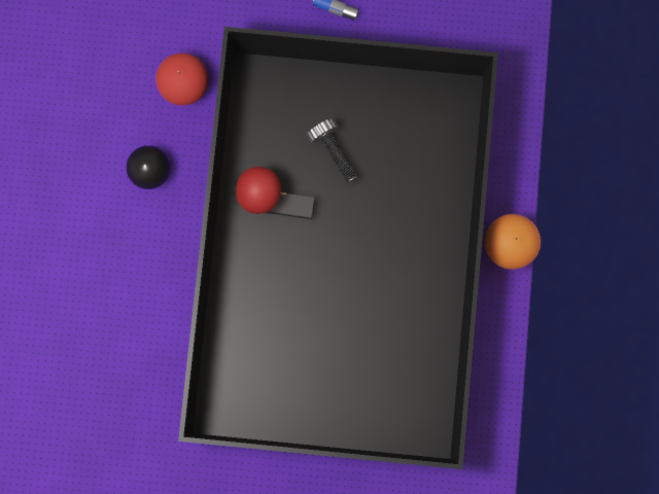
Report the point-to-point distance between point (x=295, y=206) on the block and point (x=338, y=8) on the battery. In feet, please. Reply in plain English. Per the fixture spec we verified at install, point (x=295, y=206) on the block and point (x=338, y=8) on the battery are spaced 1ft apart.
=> Point (x=295, y=206) on the block and point (x=338, y=8) on the battery are 1ft apart.
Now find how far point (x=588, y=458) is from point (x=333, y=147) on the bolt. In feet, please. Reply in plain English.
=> The direct distance between point (x=333, y=147) on the bolt and point (x=588, y=458) works out to 3.8ft.
